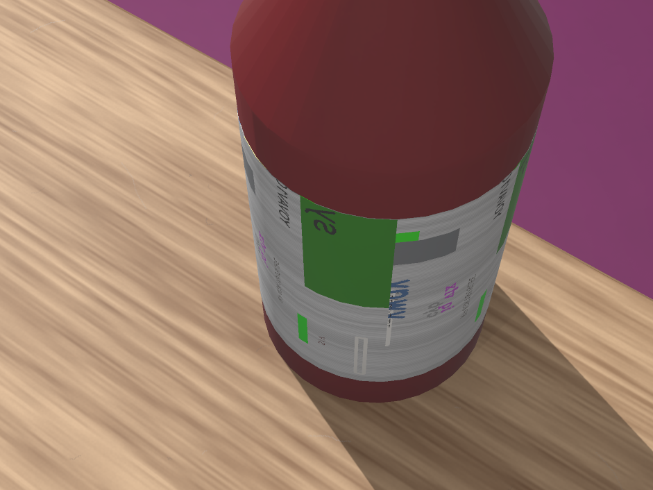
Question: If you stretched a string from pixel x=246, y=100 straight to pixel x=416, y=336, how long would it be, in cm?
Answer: 8.3

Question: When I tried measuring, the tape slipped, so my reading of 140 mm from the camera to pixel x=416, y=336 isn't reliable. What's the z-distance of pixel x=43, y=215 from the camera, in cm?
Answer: 32.4

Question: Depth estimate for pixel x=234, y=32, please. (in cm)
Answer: 21.2

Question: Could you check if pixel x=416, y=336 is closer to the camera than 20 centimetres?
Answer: No

